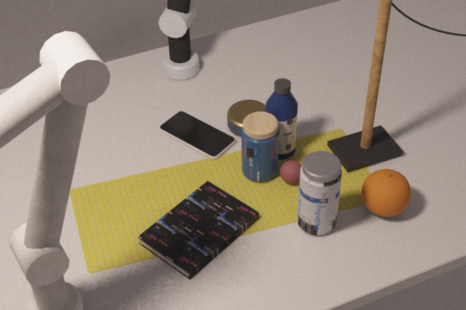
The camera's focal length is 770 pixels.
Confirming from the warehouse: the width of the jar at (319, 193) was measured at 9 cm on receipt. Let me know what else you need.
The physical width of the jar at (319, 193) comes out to 9 cm.
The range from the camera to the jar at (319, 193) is 170 cm.
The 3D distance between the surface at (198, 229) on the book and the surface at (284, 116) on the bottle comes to 36 cm.
